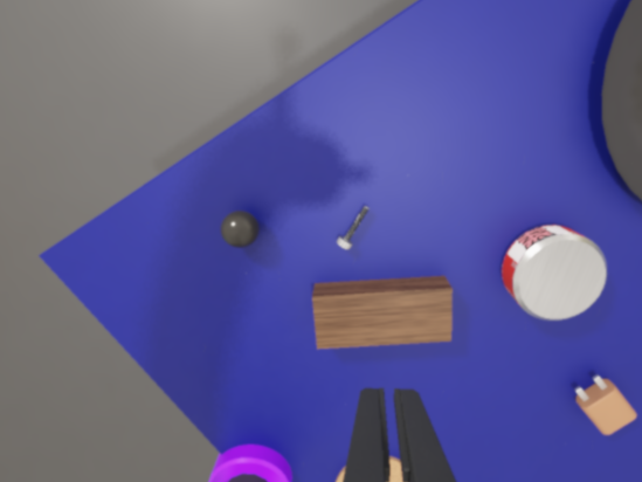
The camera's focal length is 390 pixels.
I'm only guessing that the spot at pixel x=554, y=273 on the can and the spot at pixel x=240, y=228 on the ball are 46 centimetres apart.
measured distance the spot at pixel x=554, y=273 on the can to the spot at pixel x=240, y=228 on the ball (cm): 27.8
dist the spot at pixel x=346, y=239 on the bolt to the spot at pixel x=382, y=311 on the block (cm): 7.5
